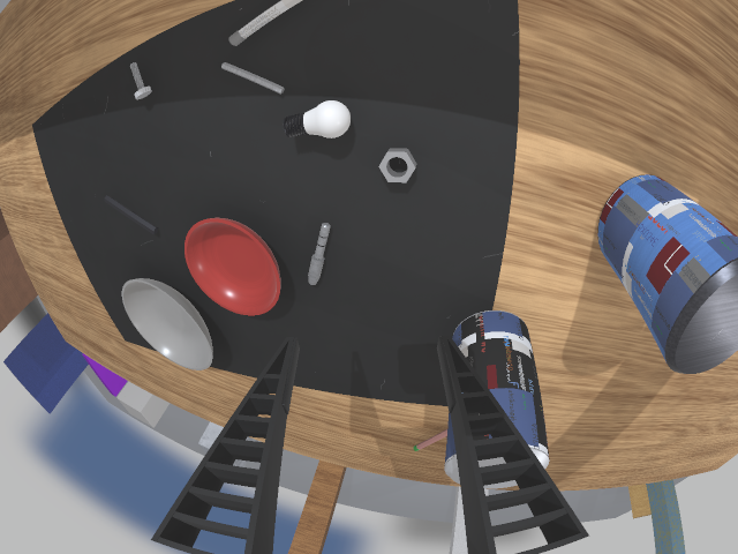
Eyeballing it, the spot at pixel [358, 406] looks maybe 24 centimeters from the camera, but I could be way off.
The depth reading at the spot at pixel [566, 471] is 39.1 centimeters.
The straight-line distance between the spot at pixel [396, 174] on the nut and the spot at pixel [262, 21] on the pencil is 13.1 centimeters.
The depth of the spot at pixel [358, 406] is 36 centimeters.
